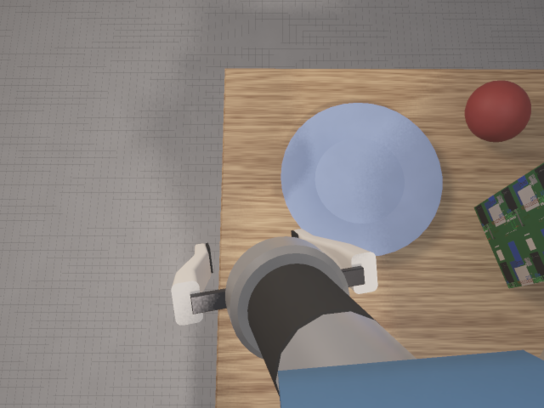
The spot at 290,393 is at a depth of 13.5 cm.
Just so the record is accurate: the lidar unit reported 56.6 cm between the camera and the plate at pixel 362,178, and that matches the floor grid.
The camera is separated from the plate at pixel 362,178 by 56.6 cm.
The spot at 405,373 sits 14.1 cm from the camera.
